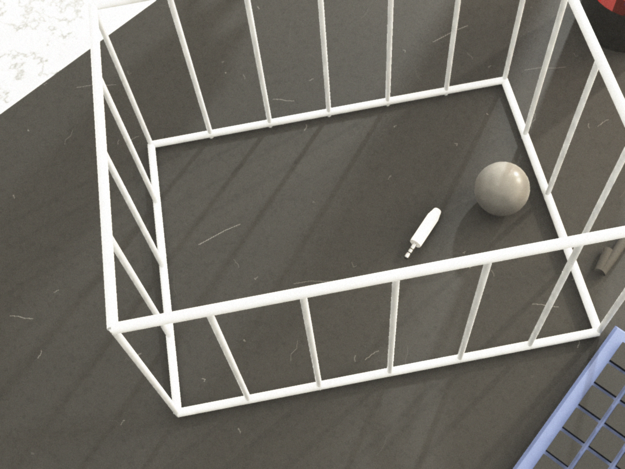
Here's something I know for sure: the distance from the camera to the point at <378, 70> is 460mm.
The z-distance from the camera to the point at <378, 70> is 460mm.
